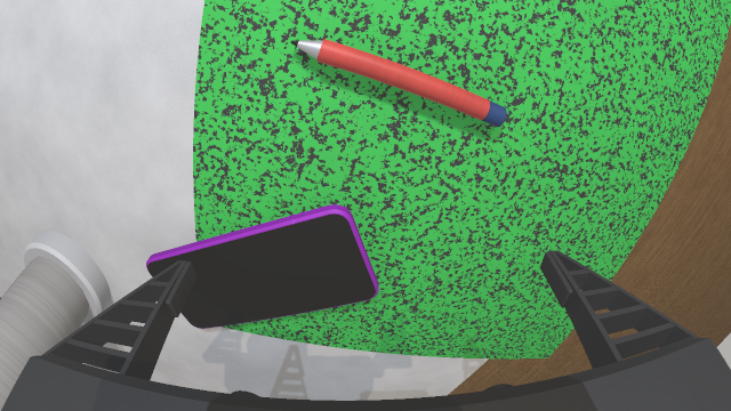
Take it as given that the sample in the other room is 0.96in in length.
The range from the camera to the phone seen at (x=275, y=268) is 8in.
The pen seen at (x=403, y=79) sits 5.7in from the camera.
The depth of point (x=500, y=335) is 10.3in.
